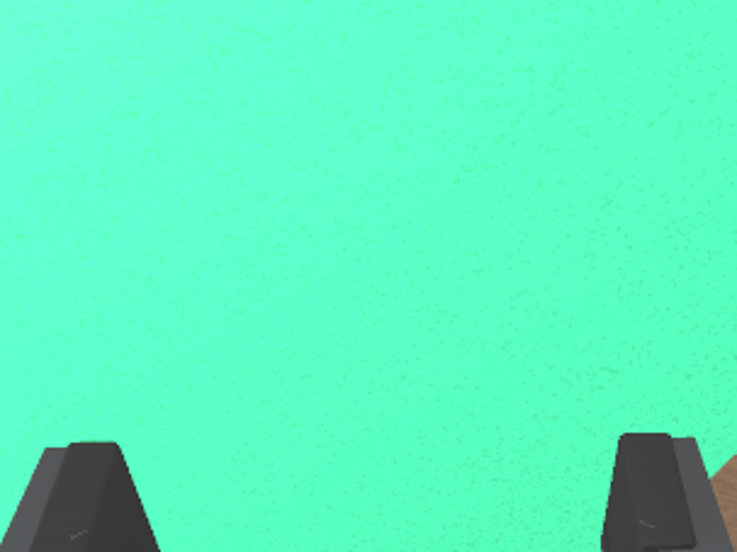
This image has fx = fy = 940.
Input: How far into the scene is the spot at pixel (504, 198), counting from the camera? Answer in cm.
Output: 37.3 centimeters.
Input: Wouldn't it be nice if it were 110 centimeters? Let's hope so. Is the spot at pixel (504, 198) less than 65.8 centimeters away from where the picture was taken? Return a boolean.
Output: True
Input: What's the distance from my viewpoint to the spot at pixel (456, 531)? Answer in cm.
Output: 53.9 centimeters.
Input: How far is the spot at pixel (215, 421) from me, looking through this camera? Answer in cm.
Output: 47.5 centimeters.
